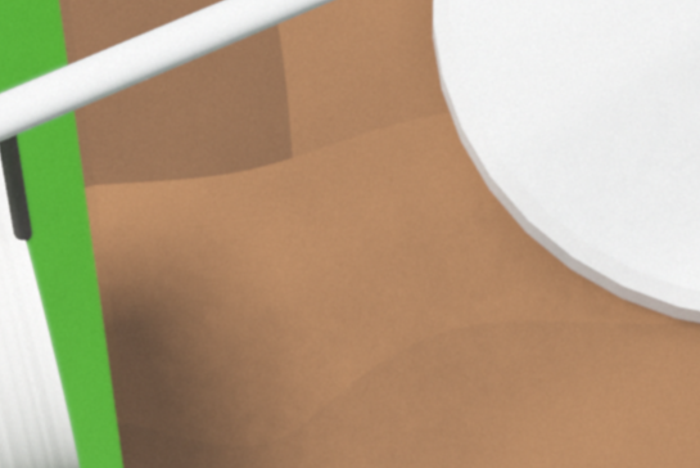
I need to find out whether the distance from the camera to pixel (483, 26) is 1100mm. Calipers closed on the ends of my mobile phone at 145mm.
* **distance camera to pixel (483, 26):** 989mm
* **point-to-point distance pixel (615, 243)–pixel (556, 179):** 17mm
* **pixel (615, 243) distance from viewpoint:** 976mm
